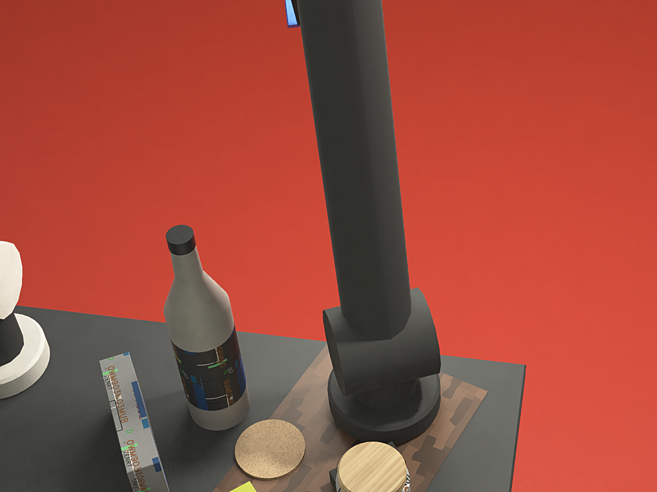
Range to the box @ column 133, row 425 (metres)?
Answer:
1.302
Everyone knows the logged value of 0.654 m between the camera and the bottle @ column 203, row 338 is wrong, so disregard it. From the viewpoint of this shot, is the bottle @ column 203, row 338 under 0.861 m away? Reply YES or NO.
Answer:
NO.
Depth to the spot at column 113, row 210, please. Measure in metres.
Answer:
2.709
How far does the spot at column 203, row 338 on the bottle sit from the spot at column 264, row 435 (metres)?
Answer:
0.175
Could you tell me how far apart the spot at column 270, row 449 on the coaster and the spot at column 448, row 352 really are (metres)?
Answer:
1.001
